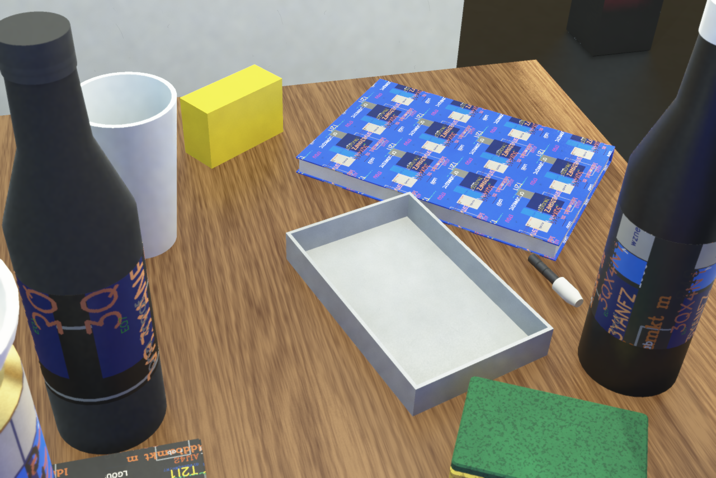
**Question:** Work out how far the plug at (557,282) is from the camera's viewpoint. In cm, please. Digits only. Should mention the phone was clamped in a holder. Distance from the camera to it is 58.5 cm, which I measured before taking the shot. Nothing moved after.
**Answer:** 58.5

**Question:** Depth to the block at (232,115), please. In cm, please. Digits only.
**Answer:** 67.8

